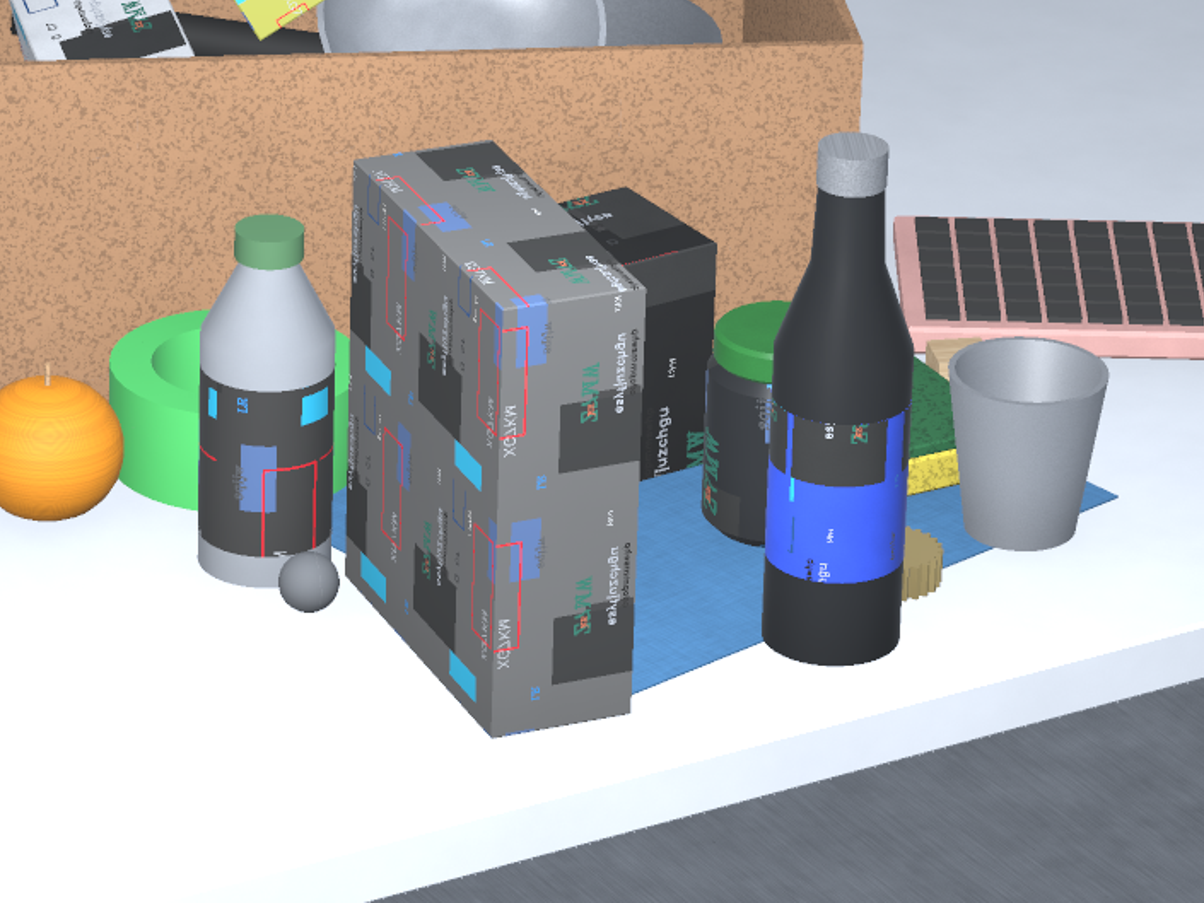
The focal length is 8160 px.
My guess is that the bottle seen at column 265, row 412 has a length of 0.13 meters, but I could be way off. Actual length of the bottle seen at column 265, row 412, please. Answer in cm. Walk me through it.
Depth ≈ 352.8 cm
Endpoints: (263, 588), (269, 214)
Size in the image = √((269 − 263)² + (588 − 214)²) = 374 px
Real size = depth × size in the image ÷ focal length = 352.8 × 374 ÷ 8160 = 16.2 cm
